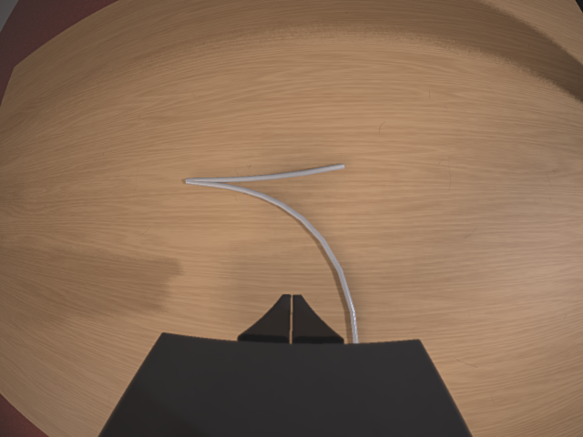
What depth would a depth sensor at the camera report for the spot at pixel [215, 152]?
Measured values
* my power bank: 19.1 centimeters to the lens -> 24.4 centimeters
